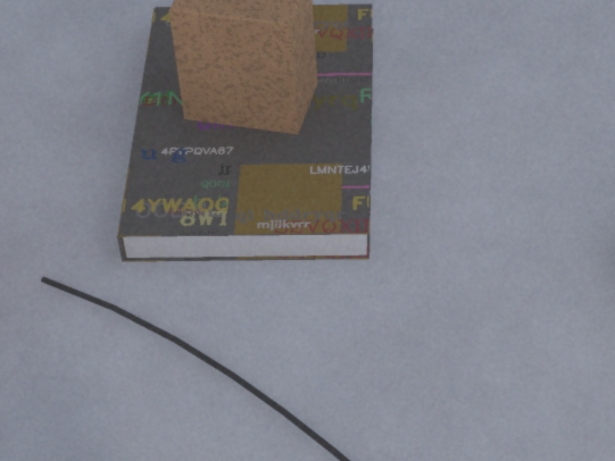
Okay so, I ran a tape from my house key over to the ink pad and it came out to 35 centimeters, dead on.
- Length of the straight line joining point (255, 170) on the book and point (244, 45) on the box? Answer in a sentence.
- The straight-line distance between point (255, 170) on the book and point (244, 45) on the box is 6.8 centimeters.
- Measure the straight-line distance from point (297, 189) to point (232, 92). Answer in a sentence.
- Point (297, 189) and point (232, 92) are 6.6 centimeters apart.
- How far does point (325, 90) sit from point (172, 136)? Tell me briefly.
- Straight-line distance, point (172, 136) to point (325, 90): 9.1 centimeters.
